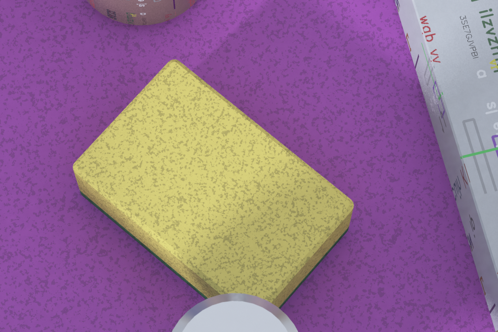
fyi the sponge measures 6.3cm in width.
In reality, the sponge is 6.3cm wide.
